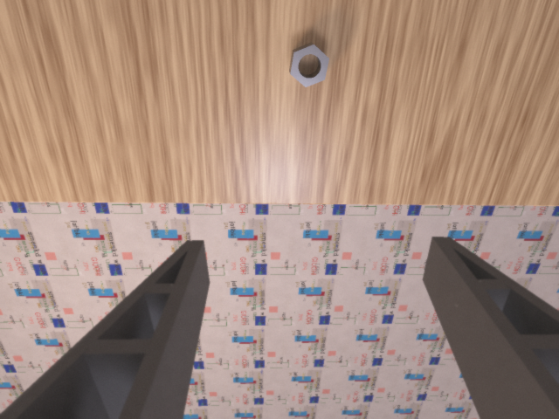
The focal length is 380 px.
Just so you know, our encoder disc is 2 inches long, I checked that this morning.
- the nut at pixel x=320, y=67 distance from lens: 14 inches
